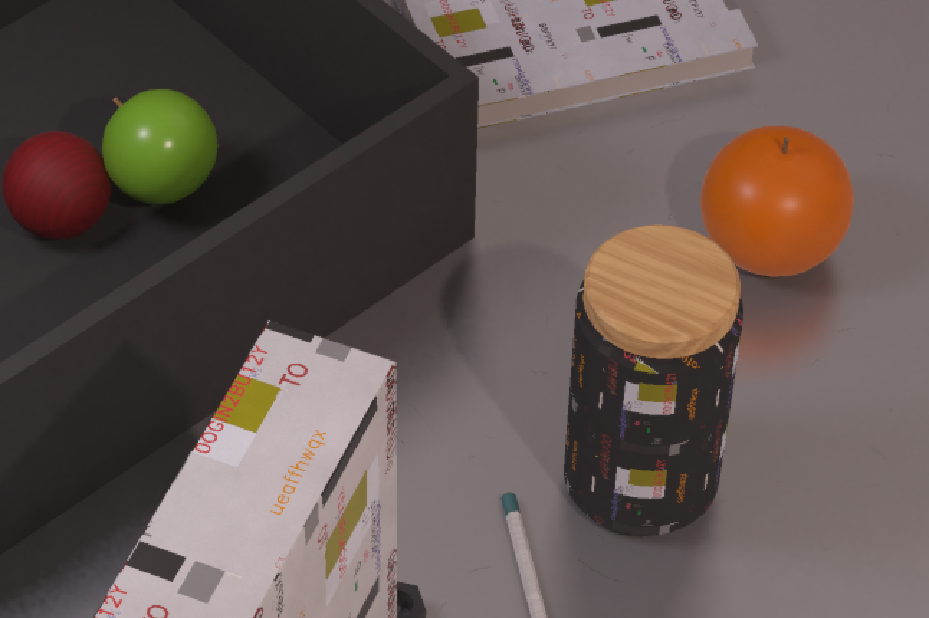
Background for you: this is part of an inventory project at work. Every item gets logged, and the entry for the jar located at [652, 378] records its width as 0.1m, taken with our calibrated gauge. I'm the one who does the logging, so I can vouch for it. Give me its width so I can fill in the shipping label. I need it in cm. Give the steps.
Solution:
Real span = 10.0 cm (your figure)
No estimate is needed, so the answer is 10.0 cm.
